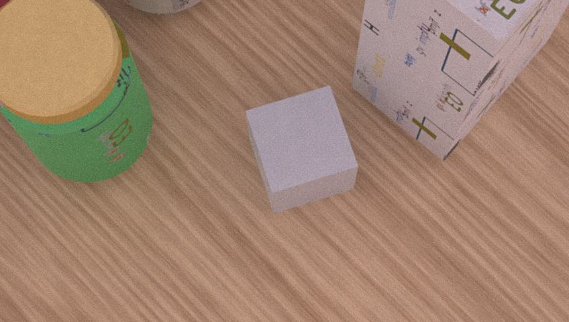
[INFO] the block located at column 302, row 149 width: 1.9 inches
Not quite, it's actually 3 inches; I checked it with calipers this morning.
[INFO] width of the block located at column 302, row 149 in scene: 3 inches
